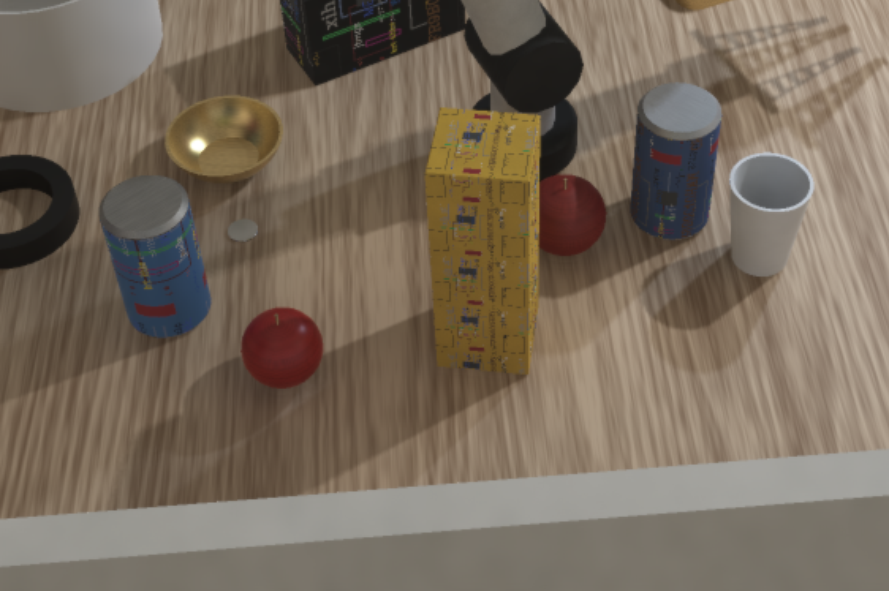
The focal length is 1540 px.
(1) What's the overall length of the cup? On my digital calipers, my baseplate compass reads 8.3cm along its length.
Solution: Roughly 9.7cm
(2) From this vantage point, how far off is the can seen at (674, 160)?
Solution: Roughly 120cm
